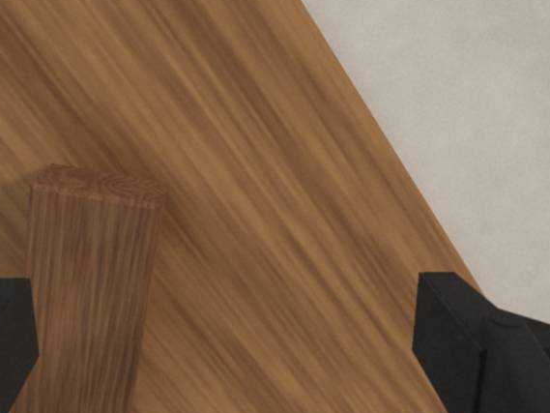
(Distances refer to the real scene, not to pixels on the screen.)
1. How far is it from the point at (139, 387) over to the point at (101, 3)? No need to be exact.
The distance is about 13cm.
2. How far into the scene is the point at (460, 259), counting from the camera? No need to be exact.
Depth: 20cm.
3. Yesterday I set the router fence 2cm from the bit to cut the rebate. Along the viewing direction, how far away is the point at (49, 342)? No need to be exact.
It's about 17cm away.
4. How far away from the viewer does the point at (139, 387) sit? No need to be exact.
Maybe 20cm.
